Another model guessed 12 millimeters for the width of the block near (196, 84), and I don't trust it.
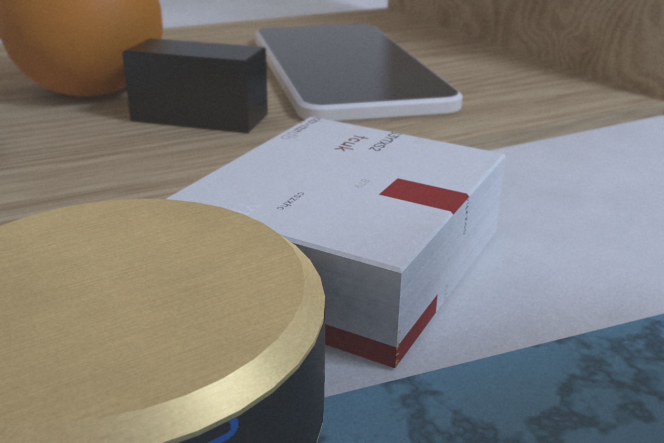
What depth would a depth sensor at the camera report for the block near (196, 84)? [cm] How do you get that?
Real size ≈ 3.6 cm
Edges: (191, 127), (198, 42)
Apparent size = √((198 − 191)² + (127 − 42)²) = 85 px
Focal length ≈ 720 px
Depth = focal length × real size / apparent size = 720 × 3.6 / 85 = 30.5 cm
